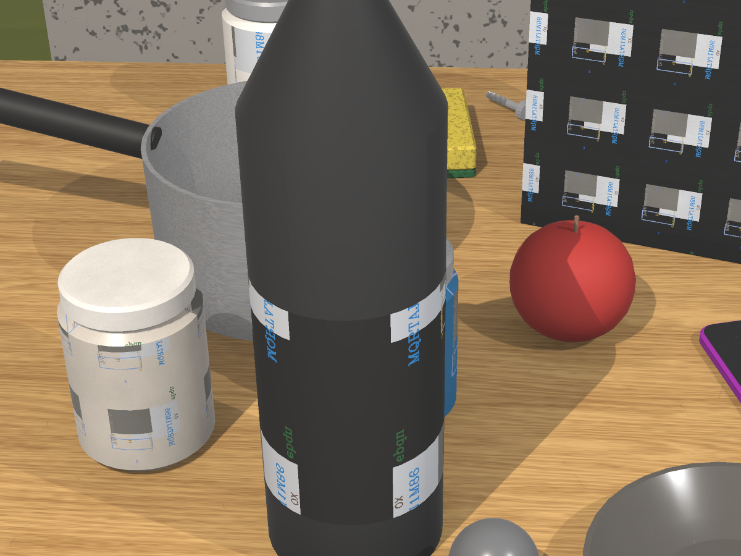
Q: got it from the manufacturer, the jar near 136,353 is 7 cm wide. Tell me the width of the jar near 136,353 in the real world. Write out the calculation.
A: Real span ≈ 7.0 cm (as stated)
Answer: 7.0 cm
